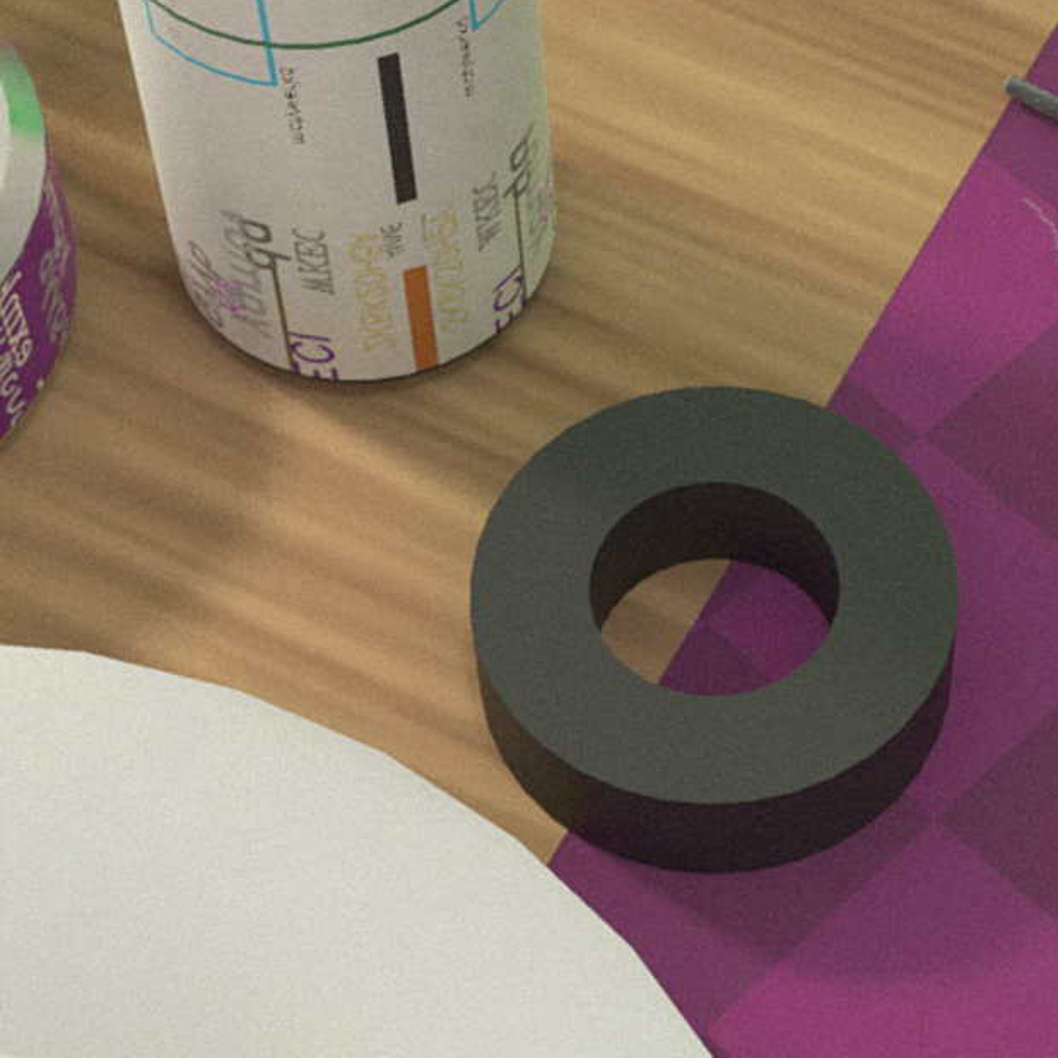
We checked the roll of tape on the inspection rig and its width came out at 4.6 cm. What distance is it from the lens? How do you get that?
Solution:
True span ≈ 4.6 cm (as stated)
Edges: (472, 630), (954, 630)
Apparent span = 954 - 472 = 482 px
Focal length ≈ 3660 px
Distance = focal length * true span / apparent span = 3660 * 4.6 / 482 = 34.9 cm
